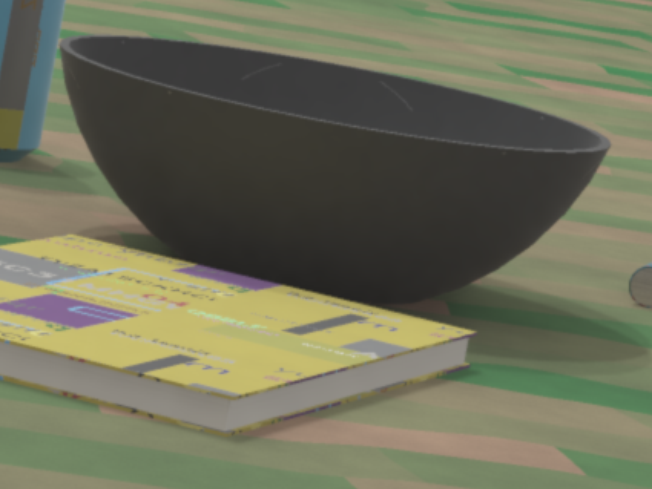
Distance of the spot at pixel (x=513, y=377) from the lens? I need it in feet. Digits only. 4.5
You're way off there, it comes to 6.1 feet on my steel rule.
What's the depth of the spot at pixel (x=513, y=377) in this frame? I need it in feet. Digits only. 6.1
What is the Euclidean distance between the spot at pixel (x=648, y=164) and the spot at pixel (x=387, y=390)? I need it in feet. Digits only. 3.1
